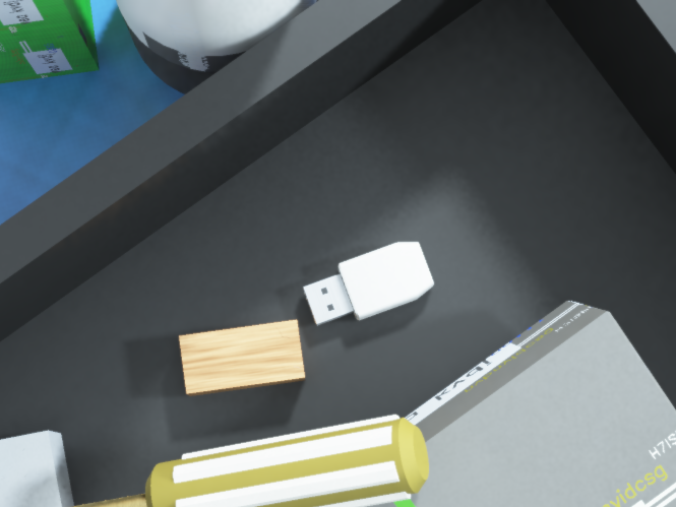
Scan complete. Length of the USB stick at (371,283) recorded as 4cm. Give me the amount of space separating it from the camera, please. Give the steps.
Real size ≈ 4.0 cm (your figure)
Opposite edges: (309, 306), (425, 264)
Apparent size = √((425 - 309)² + (306 - 264)²) = 123 px
Focal length ≈ 1770 px
Depth = focal length × real size / apparent size = 1770 × 4.0 / 123 = 57.6 cm
